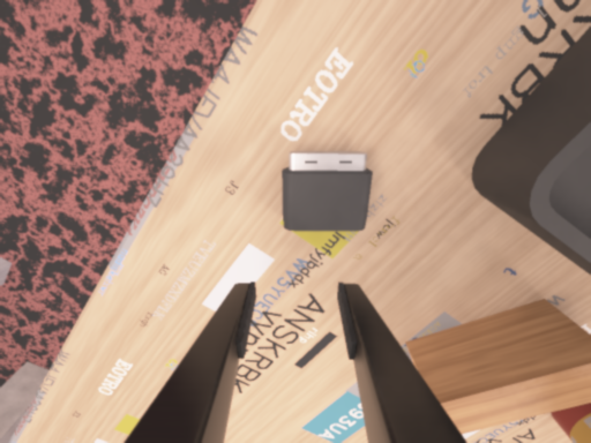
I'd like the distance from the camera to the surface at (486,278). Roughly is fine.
15 centimeters.
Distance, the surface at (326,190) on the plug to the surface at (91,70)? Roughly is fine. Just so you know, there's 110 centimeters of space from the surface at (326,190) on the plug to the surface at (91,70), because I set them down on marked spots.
Based on your figure, 110 centimeters.
